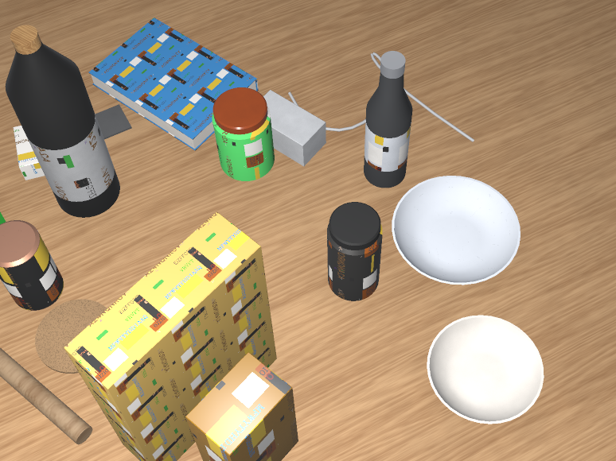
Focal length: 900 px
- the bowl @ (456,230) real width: 170 mm
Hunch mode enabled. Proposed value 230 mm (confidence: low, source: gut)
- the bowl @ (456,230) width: 170 mm
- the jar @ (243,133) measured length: 134 mm
